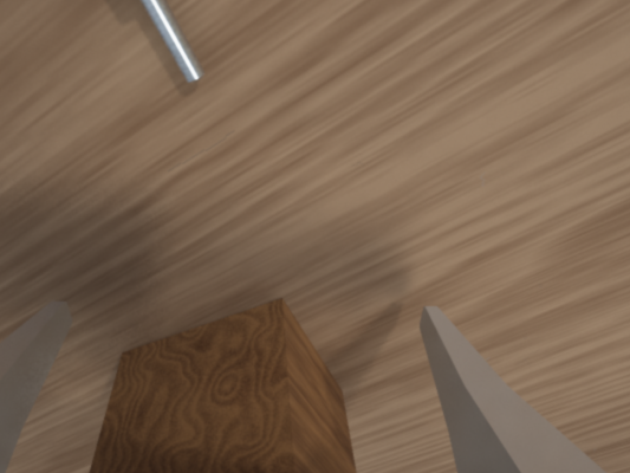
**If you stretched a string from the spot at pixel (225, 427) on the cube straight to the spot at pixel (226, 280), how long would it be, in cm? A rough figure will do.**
4 cm

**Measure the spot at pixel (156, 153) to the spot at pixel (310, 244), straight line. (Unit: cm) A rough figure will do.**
5 cm

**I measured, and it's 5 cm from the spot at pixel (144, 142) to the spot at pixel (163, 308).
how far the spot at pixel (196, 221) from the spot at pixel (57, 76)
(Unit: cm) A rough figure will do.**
4 cm

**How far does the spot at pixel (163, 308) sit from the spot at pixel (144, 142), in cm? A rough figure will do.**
5 cm

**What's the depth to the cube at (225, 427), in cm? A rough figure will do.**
10 cm

